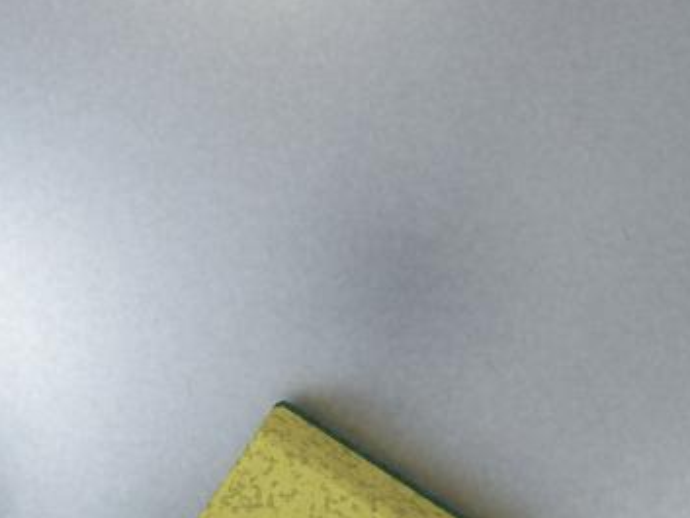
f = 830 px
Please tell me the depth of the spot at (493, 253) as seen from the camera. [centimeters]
Approx. 25.6 cm.
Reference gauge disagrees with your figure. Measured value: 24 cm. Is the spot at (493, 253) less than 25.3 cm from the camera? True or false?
True.
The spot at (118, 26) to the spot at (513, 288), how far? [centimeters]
Approx. 13.3 cm.
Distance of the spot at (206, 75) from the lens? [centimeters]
Approx. 24.3 cm.
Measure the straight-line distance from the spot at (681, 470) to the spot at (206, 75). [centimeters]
Approx. 18.1 cm.
